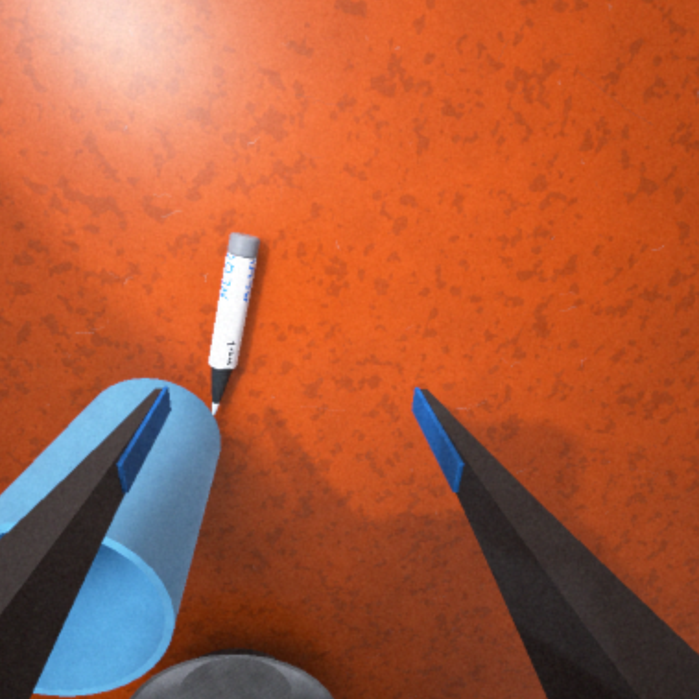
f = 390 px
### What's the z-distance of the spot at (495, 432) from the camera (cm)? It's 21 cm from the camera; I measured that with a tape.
21

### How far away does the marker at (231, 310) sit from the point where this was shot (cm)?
15.3

